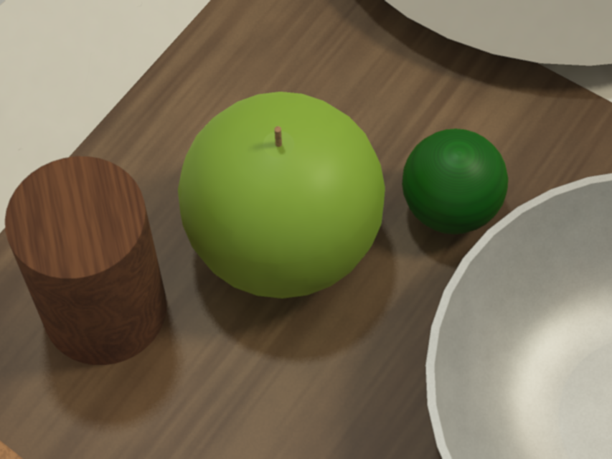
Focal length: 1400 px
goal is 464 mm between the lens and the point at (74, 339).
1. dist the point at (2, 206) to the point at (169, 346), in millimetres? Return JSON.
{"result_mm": 98}
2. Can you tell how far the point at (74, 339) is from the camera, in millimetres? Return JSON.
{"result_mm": 536}
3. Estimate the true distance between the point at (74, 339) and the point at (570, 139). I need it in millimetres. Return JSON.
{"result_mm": 228}
